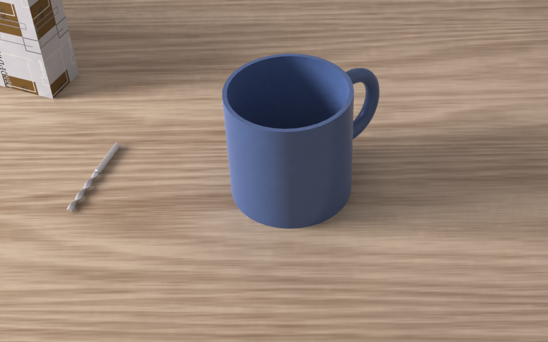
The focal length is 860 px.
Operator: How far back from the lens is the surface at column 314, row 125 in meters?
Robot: 0.523
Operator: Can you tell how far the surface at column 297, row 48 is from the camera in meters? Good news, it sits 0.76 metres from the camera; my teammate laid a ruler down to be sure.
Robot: 0.76
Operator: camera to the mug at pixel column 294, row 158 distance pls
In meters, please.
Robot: 0.552
